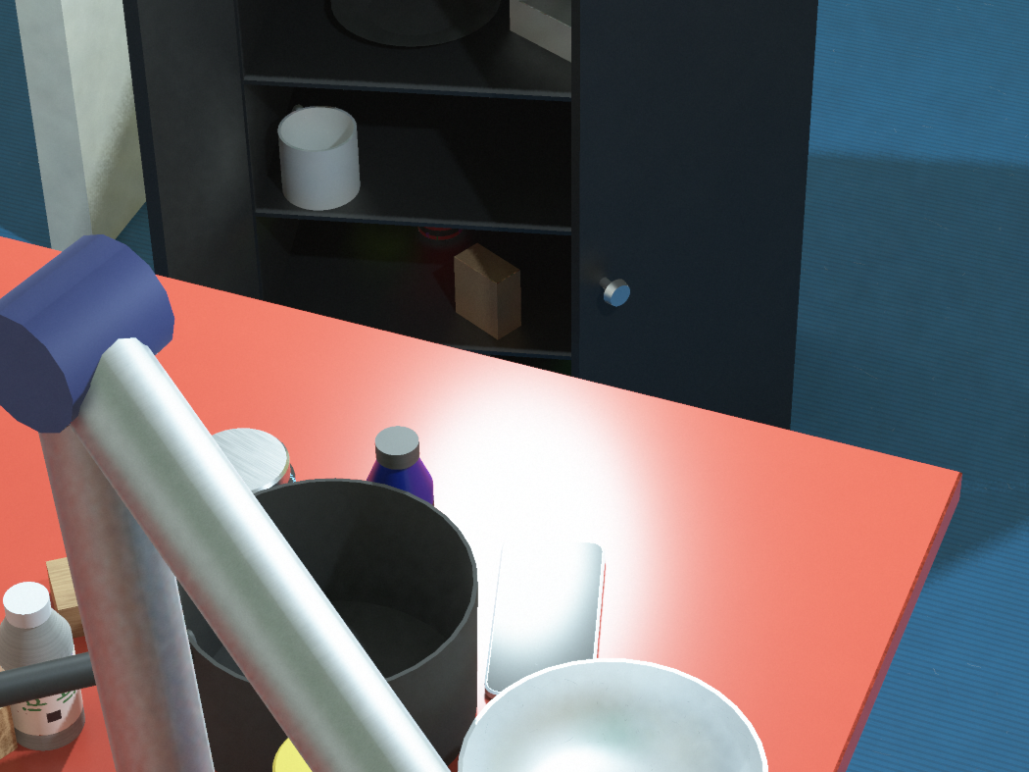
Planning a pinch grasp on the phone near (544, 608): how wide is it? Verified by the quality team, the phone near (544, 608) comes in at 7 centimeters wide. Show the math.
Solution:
Real size = 7.0 cm (given)
So the width is 7.0 cm.
